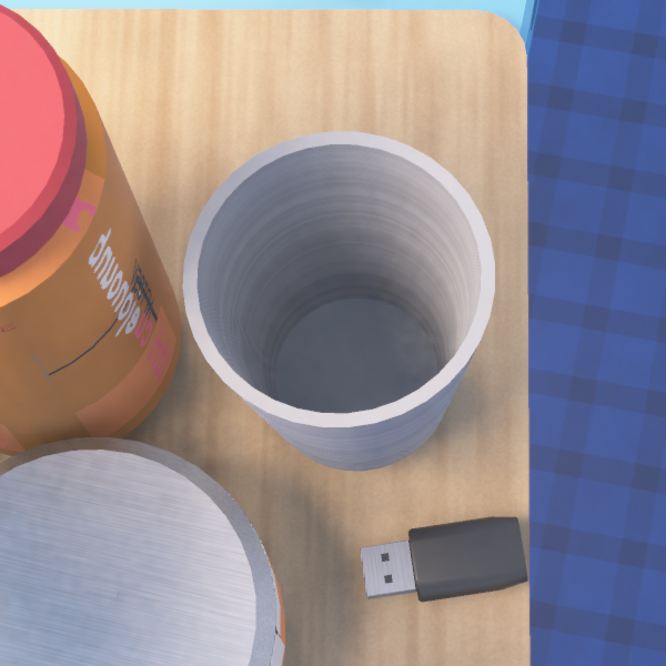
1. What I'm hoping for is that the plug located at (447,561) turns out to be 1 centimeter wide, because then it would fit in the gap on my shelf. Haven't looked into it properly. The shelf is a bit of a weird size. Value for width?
about 1.7 centimeters
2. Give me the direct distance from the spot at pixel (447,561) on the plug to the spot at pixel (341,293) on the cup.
about 7.2 centimeters
